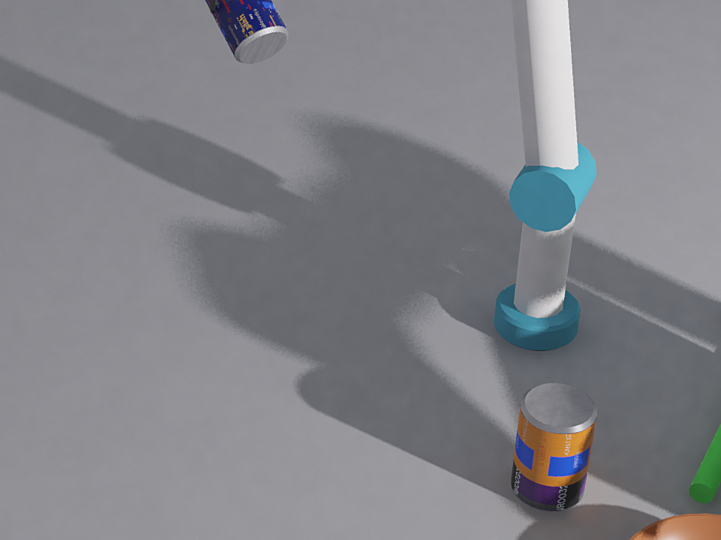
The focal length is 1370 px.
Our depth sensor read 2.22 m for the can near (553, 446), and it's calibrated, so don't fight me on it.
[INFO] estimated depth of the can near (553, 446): 2.22 m.
